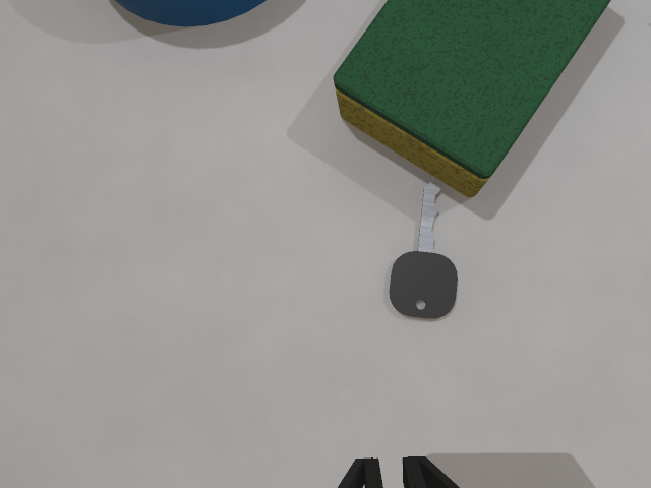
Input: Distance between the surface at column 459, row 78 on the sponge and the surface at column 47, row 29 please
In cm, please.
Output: approximately 19.3cm
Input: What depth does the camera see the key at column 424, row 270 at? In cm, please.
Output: approximately 18.8cm
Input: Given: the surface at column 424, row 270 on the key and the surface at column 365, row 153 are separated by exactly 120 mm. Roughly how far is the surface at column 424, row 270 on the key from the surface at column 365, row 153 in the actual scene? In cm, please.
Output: 12cm
